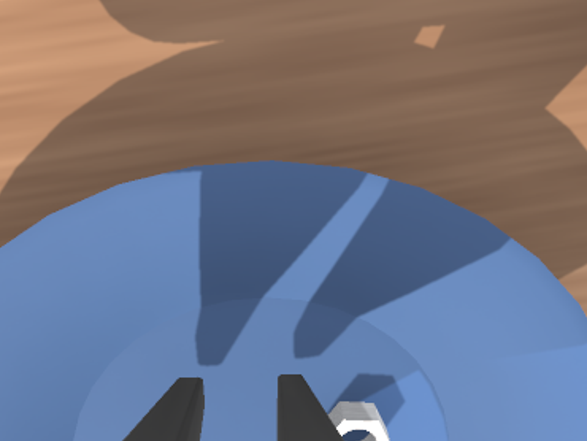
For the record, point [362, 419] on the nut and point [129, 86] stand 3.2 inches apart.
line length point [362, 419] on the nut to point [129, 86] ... 3.2 inches
